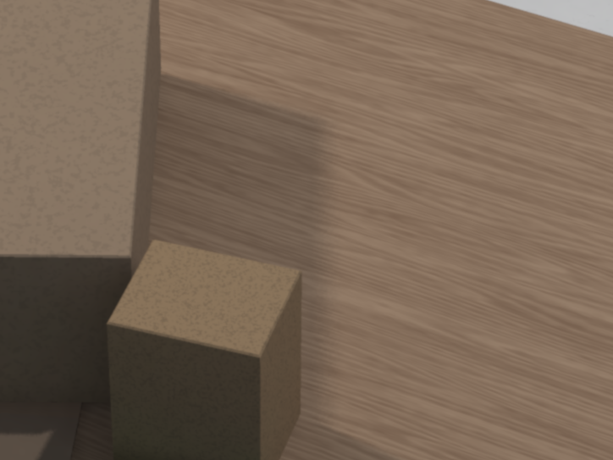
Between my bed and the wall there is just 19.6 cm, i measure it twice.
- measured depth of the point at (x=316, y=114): 141.8 cm.
